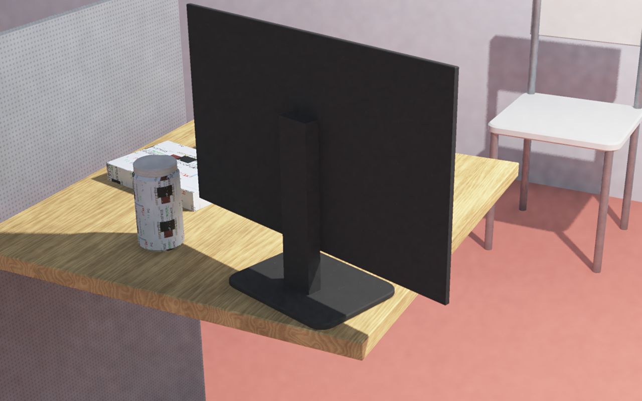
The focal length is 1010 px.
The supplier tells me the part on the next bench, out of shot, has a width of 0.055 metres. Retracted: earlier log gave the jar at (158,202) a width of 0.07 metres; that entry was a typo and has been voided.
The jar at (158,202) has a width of 0.08 metres.
